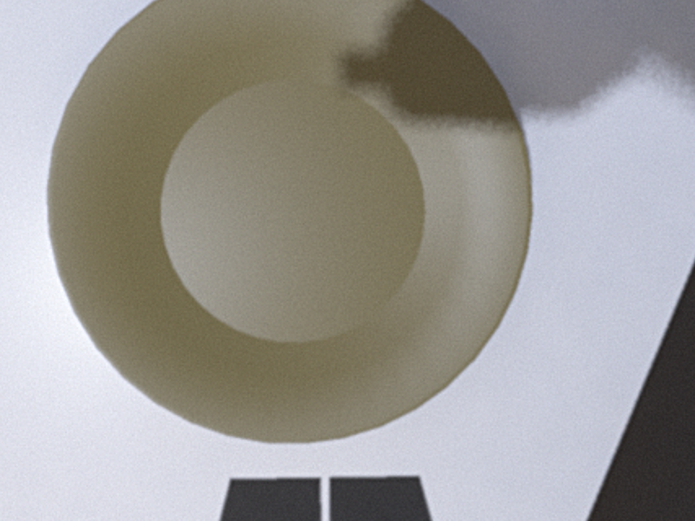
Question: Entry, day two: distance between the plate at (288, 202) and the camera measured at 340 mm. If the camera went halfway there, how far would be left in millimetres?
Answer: 170 millimeters

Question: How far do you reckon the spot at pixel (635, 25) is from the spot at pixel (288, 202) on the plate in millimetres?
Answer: about 194 millimeters

